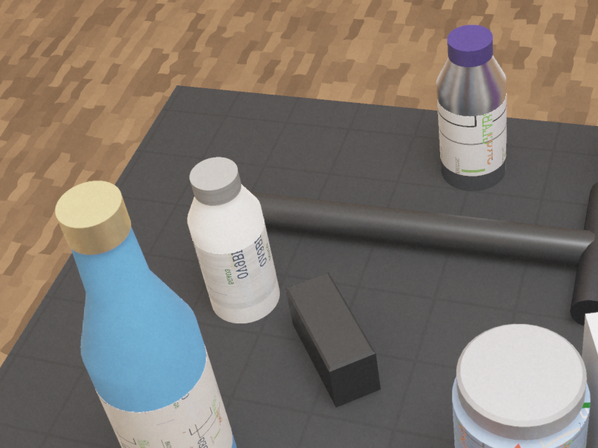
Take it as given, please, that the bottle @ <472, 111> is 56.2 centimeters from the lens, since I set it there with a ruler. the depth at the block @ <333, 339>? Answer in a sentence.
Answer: Measured from the camera, the block @ <333, 339> is 50.1 centimeters away.
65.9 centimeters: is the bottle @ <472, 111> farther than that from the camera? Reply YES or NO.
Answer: NO
